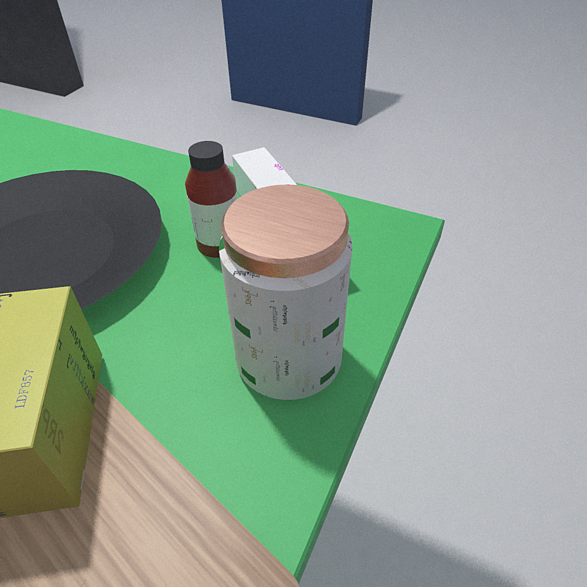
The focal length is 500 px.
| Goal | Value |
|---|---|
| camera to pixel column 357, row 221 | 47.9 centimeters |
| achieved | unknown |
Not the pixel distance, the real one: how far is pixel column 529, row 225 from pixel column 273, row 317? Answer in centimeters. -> 148.1
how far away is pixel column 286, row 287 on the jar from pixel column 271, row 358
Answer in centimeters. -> 6.9
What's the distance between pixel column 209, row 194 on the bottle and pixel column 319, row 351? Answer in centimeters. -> 18.7
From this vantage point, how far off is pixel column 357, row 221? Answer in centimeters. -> 53.2
